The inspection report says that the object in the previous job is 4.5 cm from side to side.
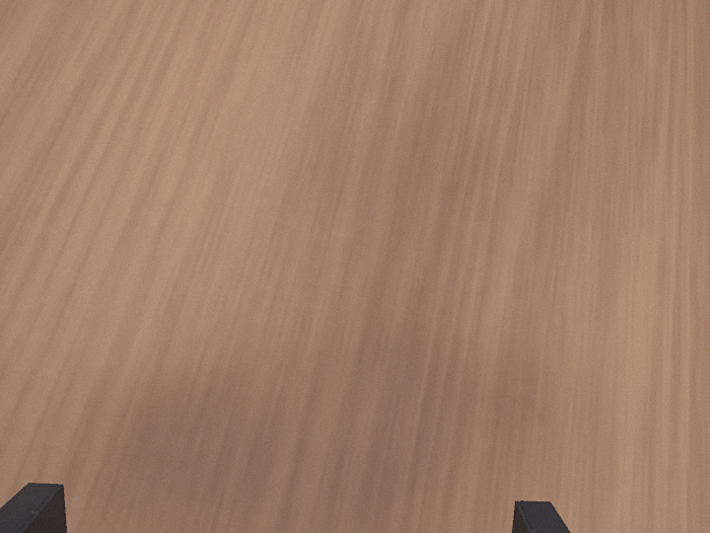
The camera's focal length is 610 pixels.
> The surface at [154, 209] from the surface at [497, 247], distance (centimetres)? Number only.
14.2
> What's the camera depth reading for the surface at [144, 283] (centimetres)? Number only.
22.1
